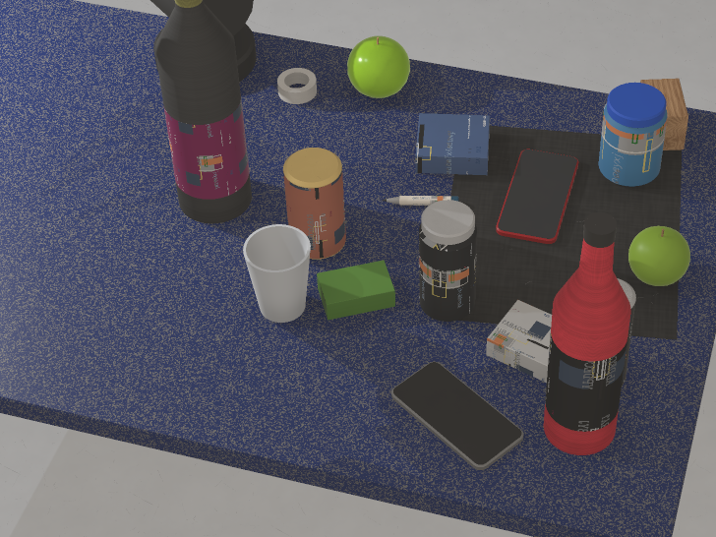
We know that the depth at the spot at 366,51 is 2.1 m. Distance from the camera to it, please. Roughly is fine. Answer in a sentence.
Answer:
The spot at 366,51 sits 2.1 m from the camera.
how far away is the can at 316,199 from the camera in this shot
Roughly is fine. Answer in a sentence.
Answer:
The distance from the camera to the can at 316,199 is 1.9 m.
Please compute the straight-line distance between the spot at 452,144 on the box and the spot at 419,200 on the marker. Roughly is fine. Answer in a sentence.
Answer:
Going straight from the spot at 452,144 on the box to the spot at 419,200 on the marker covers 0.1 m.
